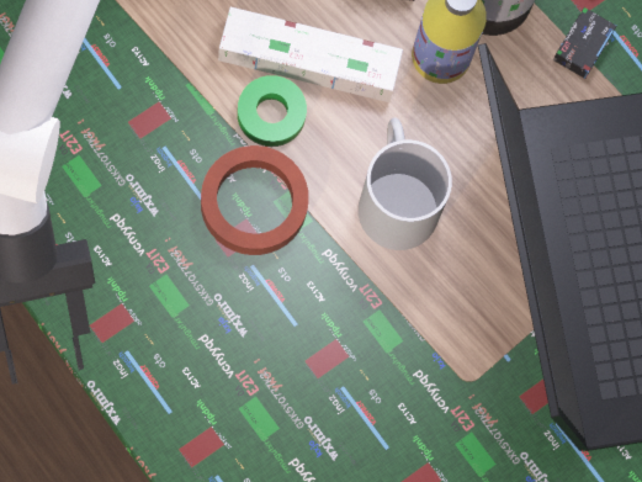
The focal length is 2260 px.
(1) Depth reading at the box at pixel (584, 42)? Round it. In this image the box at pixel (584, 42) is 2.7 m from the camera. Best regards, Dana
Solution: 2.7 m
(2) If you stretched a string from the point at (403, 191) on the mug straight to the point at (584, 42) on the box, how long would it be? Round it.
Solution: 0.3 m
